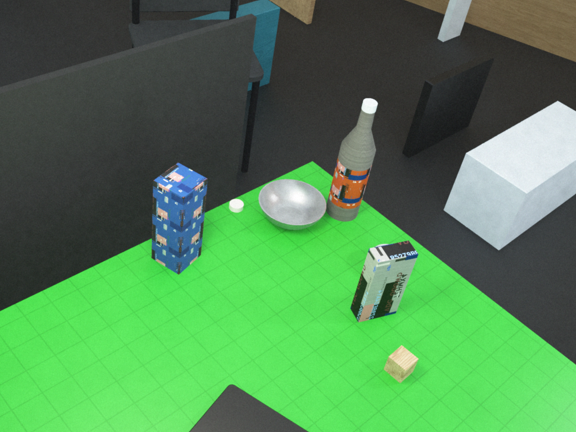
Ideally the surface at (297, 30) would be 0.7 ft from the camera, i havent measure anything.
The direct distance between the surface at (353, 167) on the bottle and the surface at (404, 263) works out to 0.9 ft.
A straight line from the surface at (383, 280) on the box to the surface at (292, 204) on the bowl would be 1.2 ft long.
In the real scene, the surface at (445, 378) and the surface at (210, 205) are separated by 3.1 ft, point to point.
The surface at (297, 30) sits 12.6 ft from the camera.
